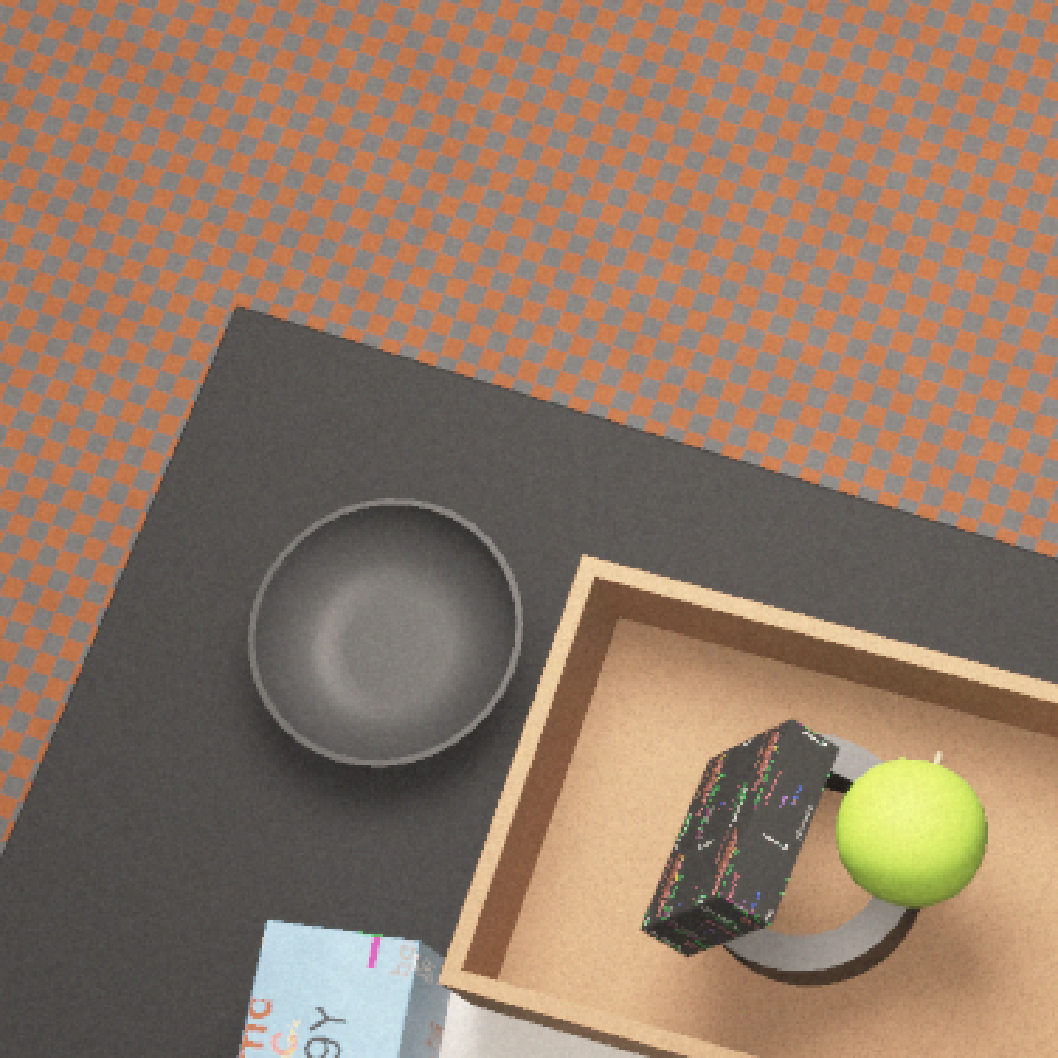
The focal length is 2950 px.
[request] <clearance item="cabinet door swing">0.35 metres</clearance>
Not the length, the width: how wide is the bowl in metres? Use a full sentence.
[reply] Measured across, the bowl comes to 0.13 metres.
